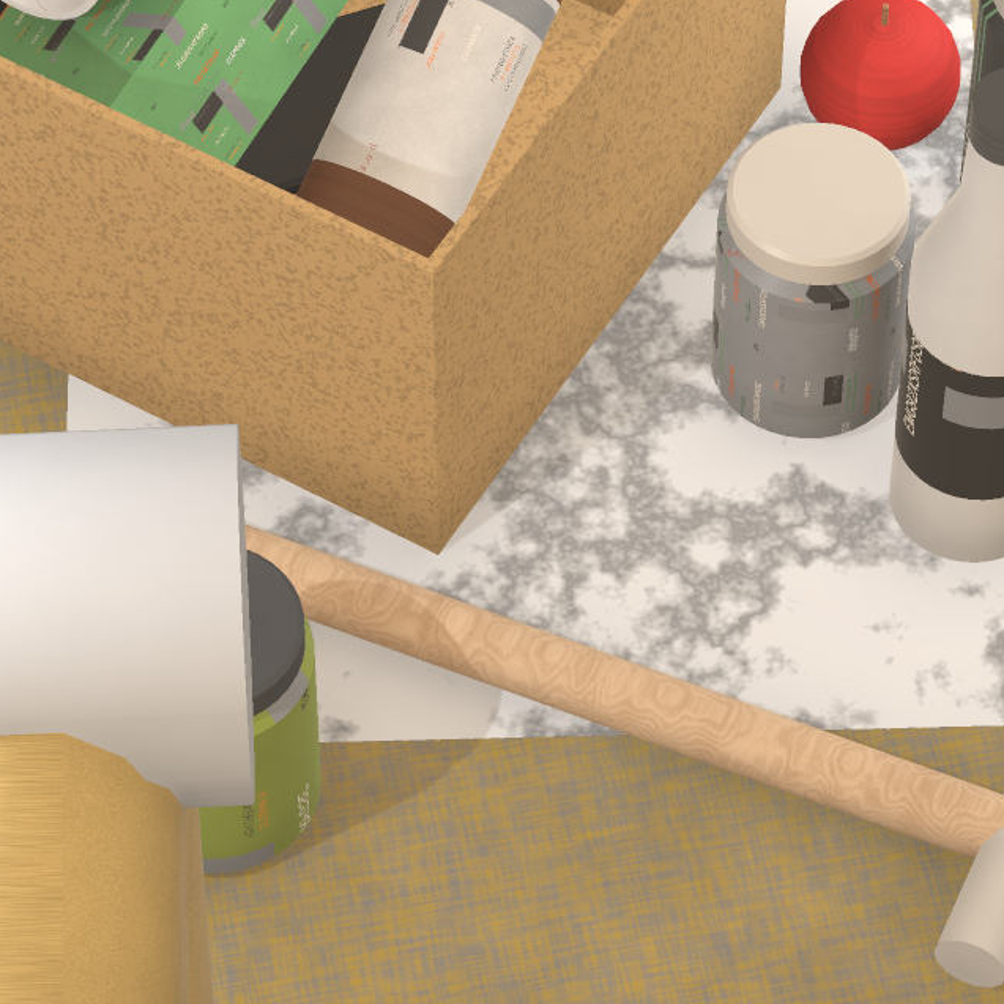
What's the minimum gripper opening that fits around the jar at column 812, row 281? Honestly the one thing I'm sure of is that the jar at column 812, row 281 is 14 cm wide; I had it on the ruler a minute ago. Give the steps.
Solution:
Real size = 14.0 cm (from the question)
No estimate is needed, so the answer is 14.0 cm.
